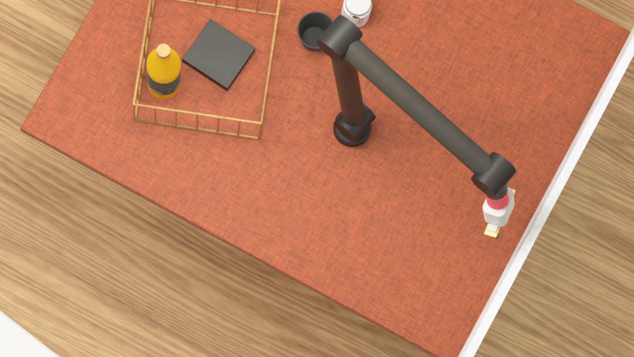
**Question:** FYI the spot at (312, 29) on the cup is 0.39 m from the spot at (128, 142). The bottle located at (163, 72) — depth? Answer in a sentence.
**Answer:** The depth at the bottle located at (163, 72) is 4.09 m.

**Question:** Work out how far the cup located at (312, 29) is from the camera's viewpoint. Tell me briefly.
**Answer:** The cup located at (312, 29) sits 4.29 m from the camera.

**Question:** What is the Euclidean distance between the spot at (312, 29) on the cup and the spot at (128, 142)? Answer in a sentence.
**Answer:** In the real scene, the spot at (312, 29) on the cup and the spot at (128, 142) are separated by 0.39 m, point to point.

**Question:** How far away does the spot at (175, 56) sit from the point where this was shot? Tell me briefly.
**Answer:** The spot at (175, 56) is at a depth of 4.1 m.

